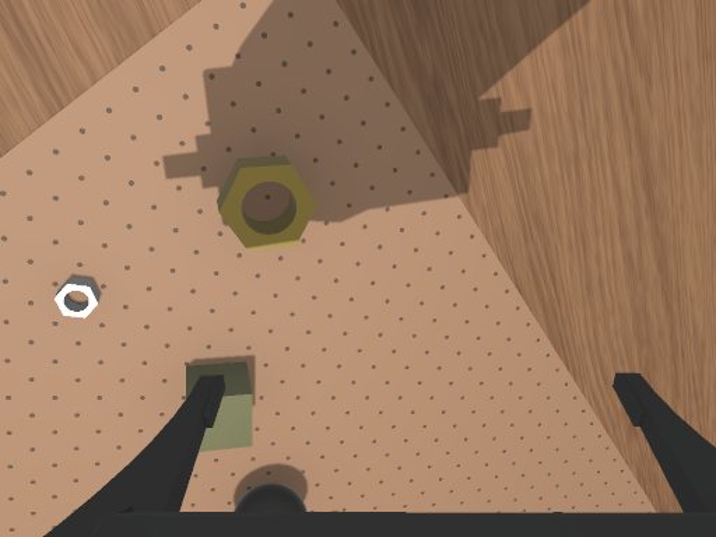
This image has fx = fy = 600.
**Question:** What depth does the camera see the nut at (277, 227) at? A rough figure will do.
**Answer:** The distance between the lens and the nut at (277, 227) is 11 in.

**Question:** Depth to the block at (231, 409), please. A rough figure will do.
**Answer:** The camera is separated from the block at (231, 409) by 11 in.

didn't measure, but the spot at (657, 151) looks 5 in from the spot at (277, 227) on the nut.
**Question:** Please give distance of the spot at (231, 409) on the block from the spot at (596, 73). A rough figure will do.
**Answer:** The straight-line distance between the spot at (231, 409) on the block and the spot at (596, 73) is 10 in.

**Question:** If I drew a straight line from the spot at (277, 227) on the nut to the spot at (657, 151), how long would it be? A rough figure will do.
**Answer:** The 3D distance between the spot at (277, 227) on the nut and the spot at (657, 151) comes to 9 in.

